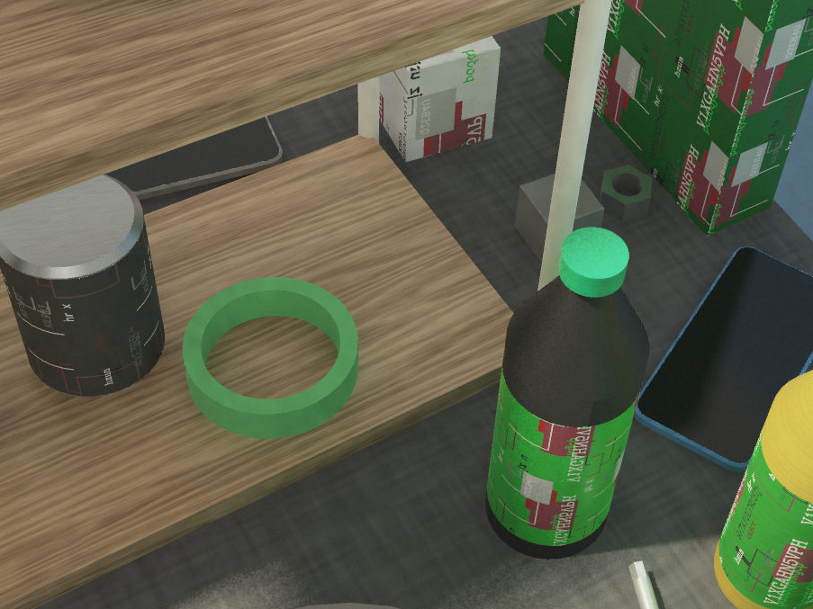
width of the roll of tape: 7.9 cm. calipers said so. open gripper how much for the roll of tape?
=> 7.9 cm.
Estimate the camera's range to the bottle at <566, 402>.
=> 54.1 cm.
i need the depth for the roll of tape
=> 68.1 cm.
